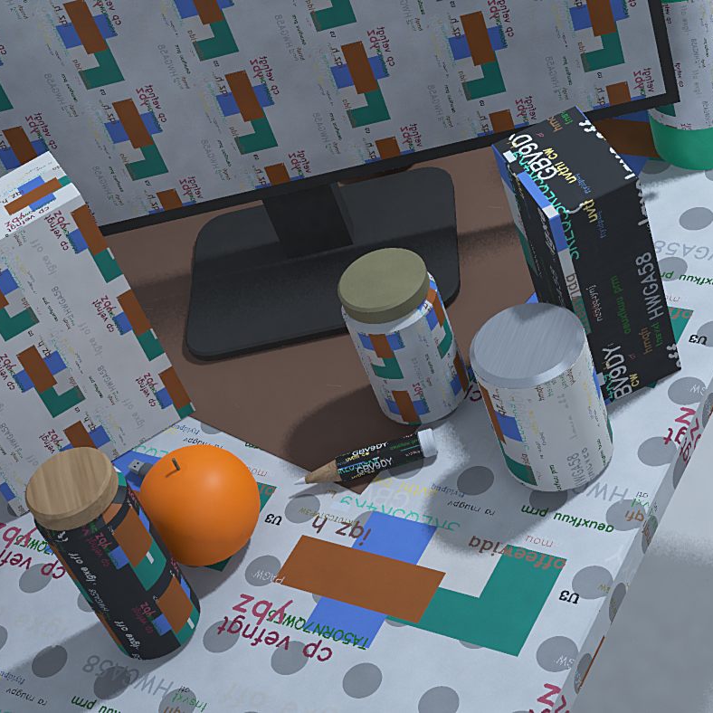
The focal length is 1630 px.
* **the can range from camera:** 1 metre.
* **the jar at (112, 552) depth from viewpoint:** 0.99 metres.
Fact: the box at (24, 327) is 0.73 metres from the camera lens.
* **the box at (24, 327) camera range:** 0.73 metres.
